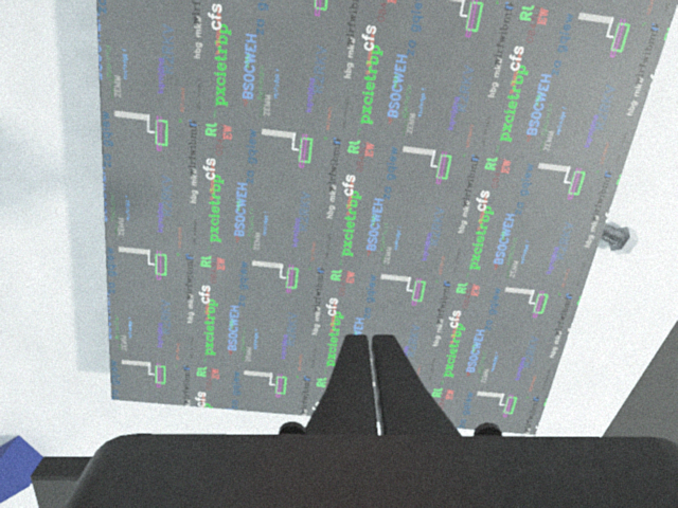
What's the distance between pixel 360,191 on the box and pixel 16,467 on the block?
Approx. 9.5 inches
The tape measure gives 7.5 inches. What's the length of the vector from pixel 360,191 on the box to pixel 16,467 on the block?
7.5 inches
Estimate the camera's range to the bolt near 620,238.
Approx. 8 inches
